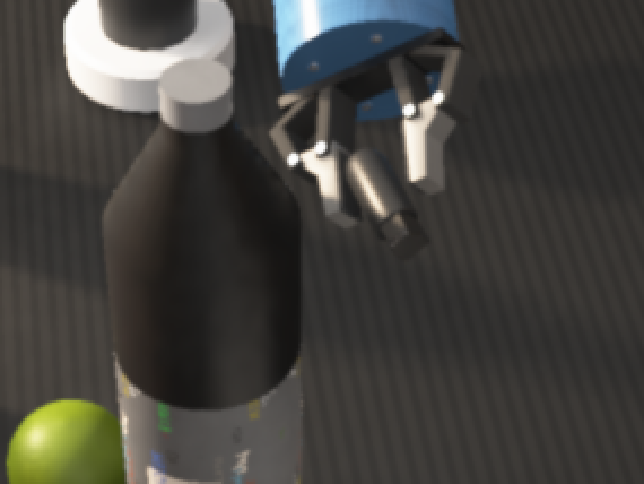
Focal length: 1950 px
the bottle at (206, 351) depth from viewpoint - 85.8 centimetres
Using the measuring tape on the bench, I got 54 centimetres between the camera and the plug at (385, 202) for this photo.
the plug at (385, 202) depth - 54 centimetres
